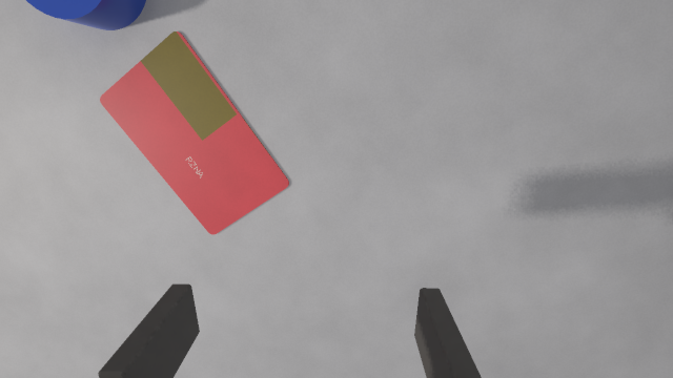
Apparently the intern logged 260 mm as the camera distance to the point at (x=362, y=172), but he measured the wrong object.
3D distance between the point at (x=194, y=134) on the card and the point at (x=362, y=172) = 84 mm
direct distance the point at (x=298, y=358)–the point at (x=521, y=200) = 154 mm
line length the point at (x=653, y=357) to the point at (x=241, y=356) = 235 mm
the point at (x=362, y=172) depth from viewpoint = 149 mm
